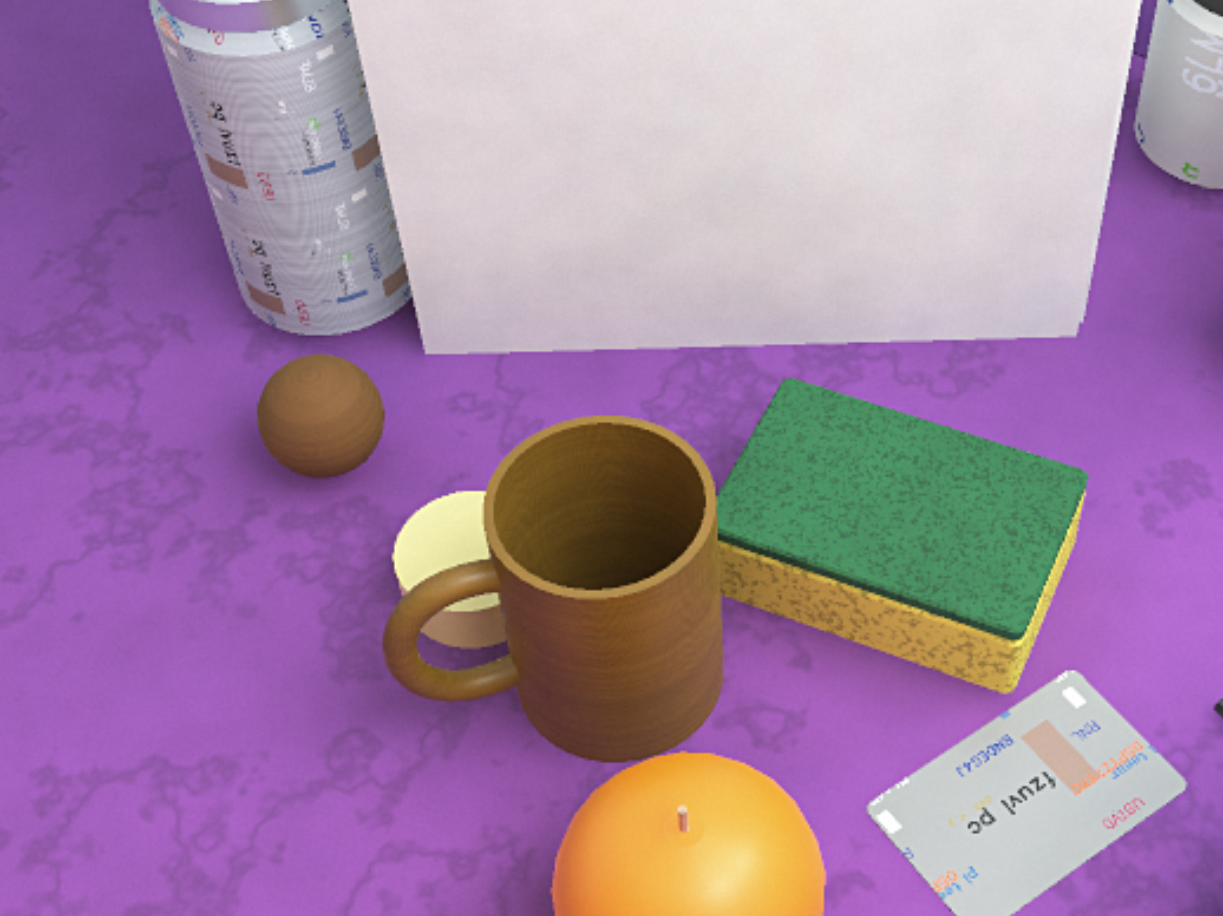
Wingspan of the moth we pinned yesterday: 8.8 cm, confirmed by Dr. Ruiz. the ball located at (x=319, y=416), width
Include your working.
Depth ~ 63.1 cm
Opposite edges: (258, 416), (383, 416)
Size in pixels = 383 - 258 = 125 px
Focal length ~ 1870 px
Physical size = depth * size in pixels / focal length = 63.1 * 125 / 1870 = 4.2 cm
